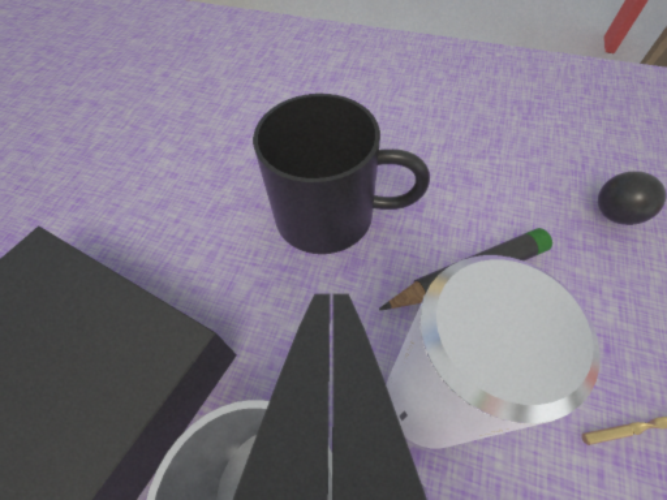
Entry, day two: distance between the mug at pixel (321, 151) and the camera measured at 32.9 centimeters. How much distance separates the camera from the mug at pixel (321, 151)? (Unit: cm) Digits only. 32.9
